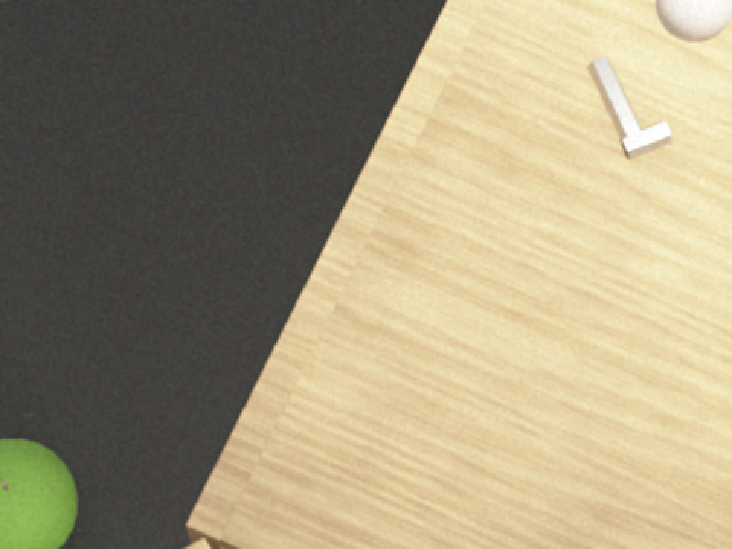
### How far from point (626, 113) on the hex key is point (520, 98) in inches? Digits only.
1.4

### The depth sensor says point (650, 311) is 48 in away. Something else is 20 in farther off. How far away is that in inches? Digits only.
68

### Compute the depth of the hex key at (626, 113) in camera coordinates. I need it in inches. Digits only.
48.5

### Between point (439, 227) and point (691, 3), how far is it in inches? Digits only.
4.5

